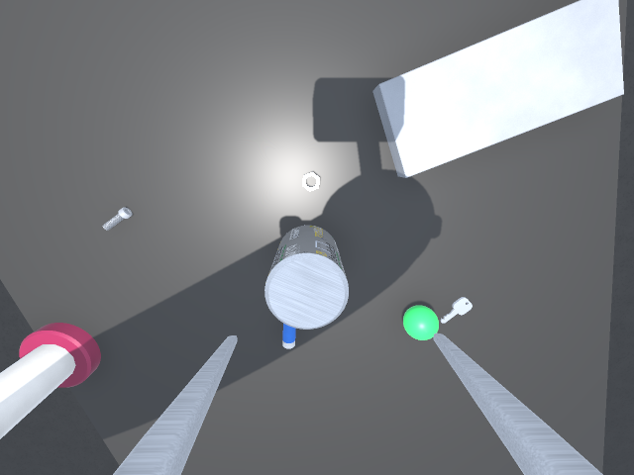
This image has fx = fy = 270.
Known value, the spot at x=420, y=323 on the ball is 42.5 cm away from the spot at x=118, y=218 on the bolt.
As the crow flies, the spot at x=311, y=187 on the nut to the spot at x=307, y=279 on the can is 13.6 cm.
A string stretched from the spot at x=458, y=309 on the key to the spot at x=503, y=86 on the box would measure 29.7 cm.
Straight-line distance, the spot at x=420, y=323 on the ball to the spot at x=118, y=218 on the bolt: 42.5 cm.
